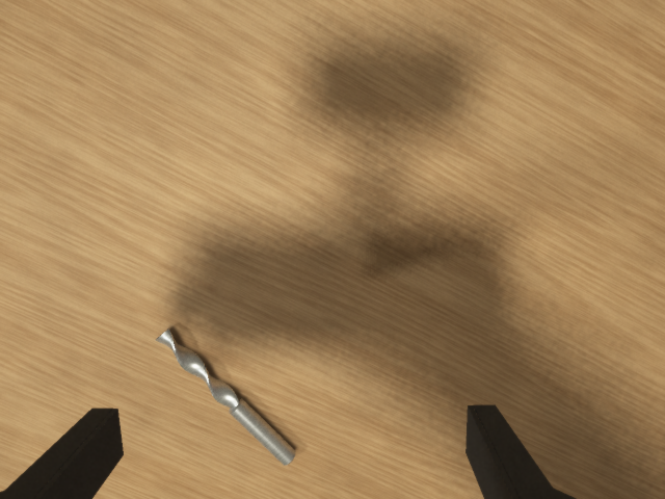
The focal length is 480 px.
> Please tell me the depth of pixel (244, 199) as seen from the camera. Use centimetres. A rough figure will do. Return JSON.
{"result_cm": 23}
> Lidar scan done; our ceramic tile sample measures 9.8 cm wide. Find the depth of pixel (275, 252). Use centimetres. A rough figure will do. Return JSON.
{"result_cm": 24}
